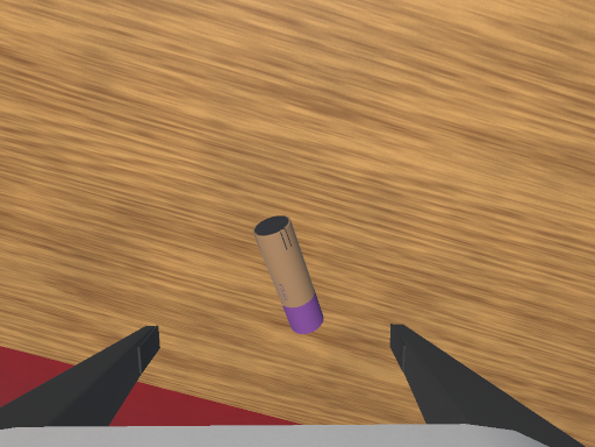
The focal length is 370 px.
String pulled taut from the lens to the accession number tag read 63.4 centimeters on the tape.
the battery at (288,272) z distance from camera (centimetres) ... 19.7
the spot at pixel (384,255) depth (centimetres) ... 20.9
